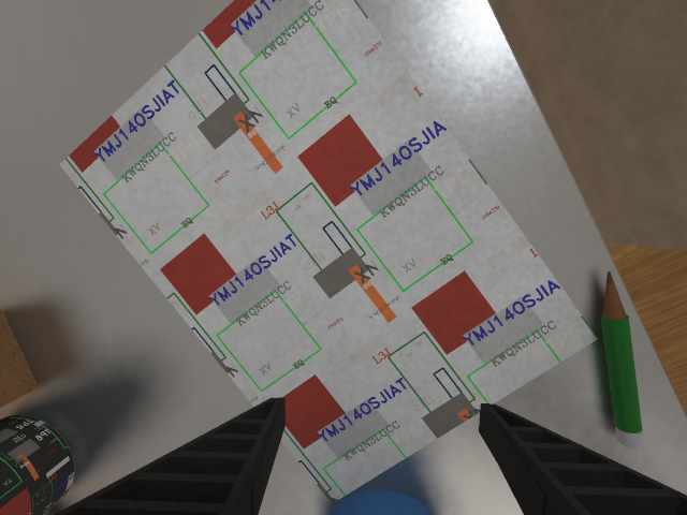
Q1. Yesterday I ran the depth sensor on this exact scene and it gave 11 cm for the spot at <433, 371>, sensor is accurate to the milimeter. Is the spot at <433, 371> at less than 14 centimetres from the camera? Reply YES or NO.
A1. YES

